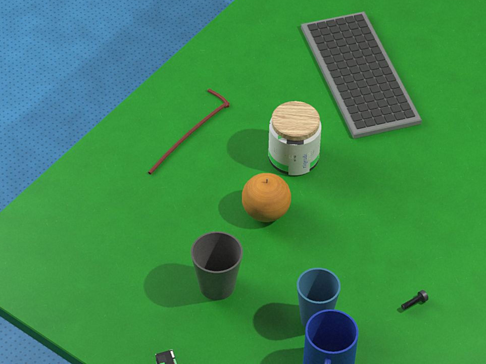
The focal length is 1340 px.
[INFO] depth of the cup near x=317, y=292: 7 ft
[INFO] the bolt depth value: 7.1 ft
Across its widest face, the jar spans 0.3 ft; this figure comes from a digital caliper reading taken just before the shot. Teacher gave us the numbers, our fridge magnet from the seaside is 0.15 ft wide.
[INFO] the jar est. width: 0.3 ft
